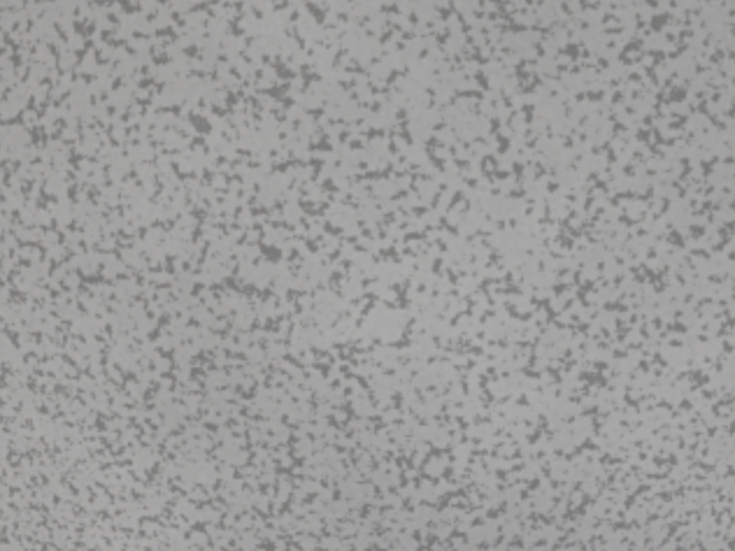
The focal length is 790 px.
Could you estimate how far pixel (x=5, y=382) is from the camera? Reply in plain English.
About 3.6 inches from the camera.

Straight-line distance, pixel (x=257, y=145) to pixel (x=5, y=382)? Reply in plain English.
~1.8 inches

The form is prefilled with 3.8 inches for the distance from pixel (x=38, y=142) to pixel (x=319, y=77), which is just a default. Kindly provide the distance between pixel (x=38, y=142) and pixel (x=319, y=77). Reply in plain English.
That's roughly 1.3 inches.

